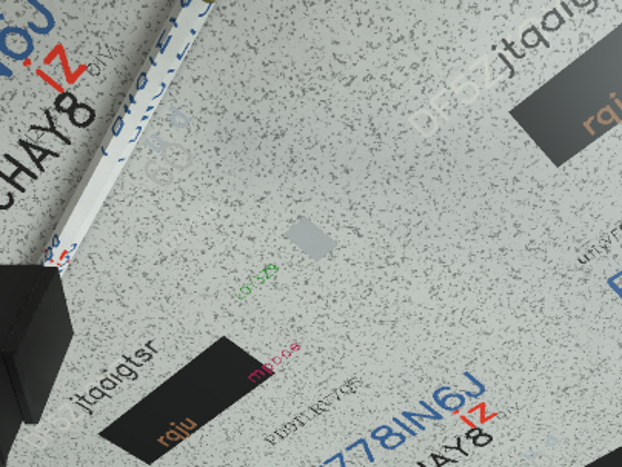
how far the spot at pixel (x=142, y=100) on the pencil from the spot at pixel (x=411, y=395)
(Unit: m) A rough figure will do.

0.15 m.

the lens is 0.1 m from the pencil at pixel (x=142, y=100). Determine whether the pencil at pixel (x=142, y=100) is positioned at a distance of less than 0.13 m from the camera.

Yep.

